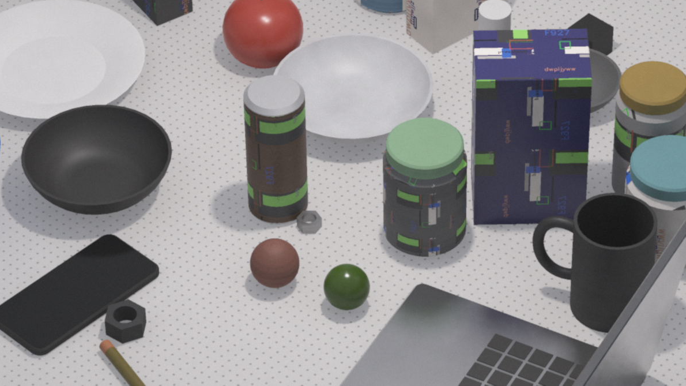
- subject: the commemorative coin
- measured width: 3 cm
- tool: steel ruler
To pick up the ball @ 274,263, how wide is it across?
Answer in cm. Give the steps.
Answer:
Depth ≈ 271.0 cm
Edges: (257, 245), (291, 280)
Apparent size = √((291 − 257)² + (280 − 245)²) = 49 px
Focal length ≈ 3170 px
Real size = depth × apparent size / focal length = 271.0 × 49 / 3170 = 4.2 cm
